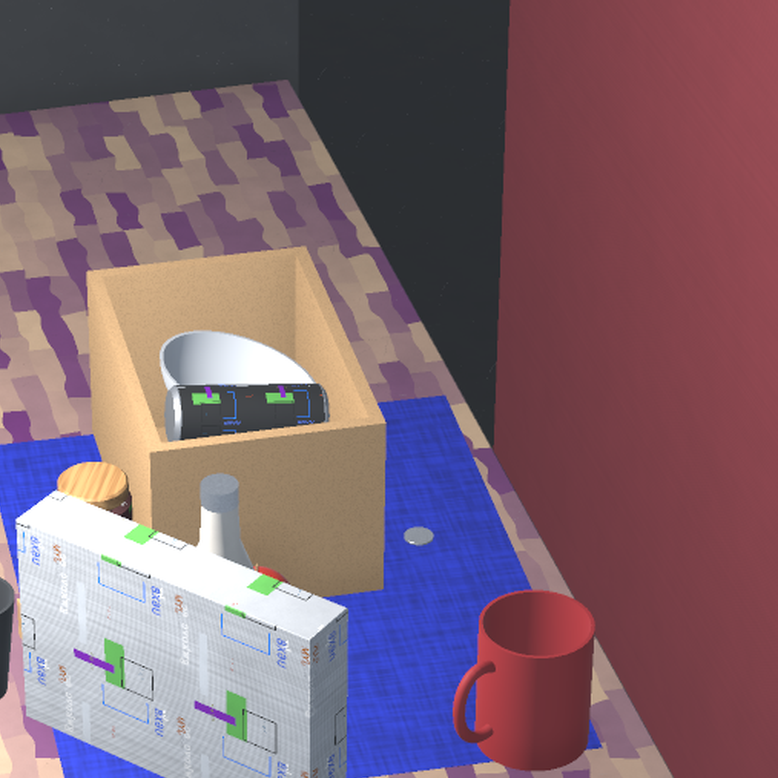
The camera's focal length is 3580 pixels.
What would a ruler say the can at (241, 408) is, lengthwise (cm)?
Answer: 14 cm
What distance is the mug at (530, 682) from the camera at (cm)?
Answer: 281 cm
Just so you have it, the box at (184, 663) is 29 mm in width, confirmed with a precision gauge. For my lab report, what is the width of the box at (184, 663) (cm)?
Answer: I think there's been a mix-up: it looks like 29 cm, not 29 mm.
